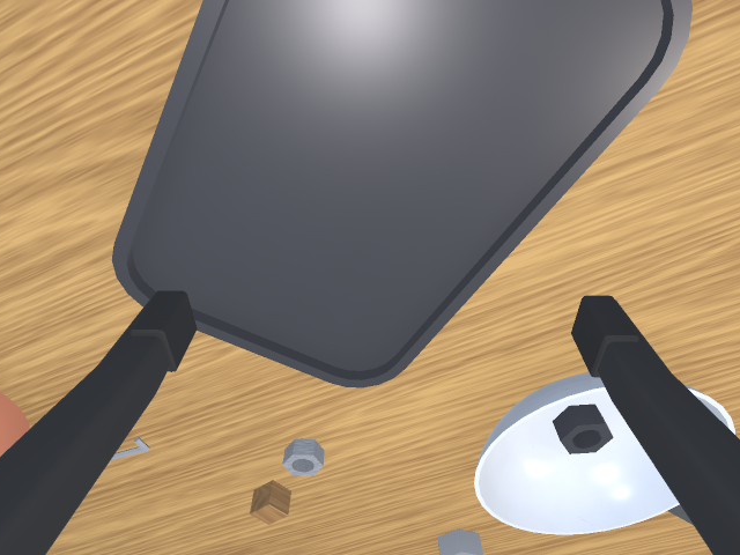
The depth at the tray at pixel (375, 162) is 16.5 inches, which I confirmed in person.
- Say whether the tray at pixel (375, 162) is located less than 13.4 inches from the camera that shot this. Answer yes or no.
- No
